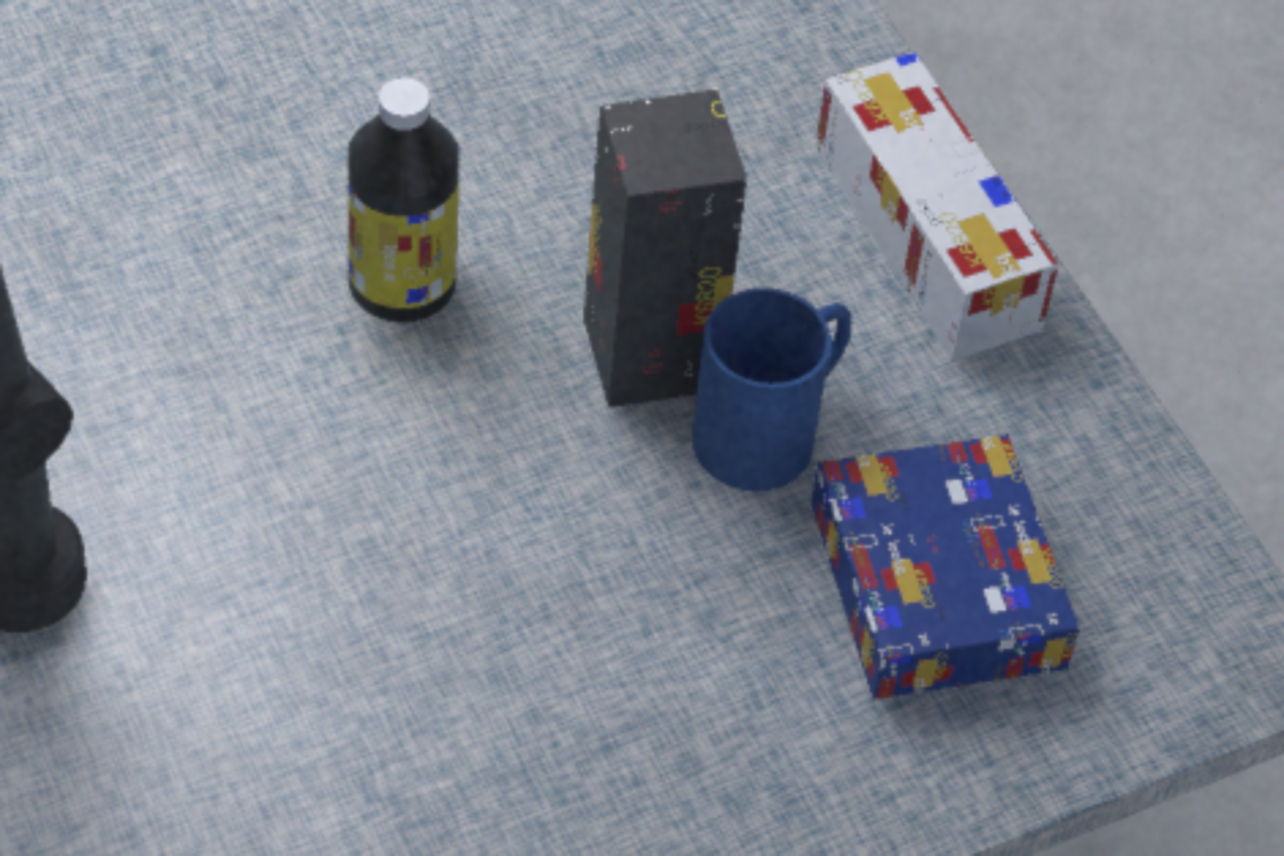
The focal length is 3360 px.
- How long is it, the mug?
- 0.12 metres
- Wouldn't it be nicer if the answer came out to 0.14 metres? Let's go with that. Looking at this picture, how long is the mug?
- 0.12 metres
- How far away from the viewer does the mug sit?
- 2 metres
